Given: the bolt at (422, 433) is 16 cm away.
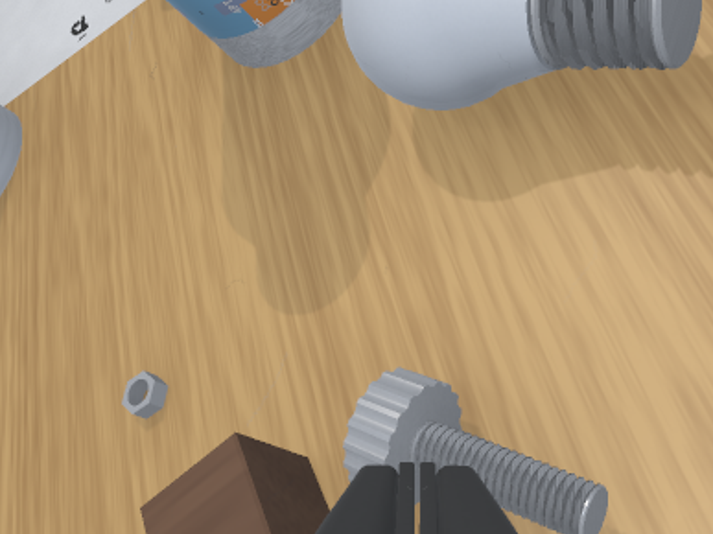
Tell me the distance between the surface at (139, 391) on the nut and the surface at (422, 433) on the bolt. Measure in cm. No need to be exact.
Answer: 10
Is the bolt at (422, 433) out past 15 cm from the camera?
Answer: yes
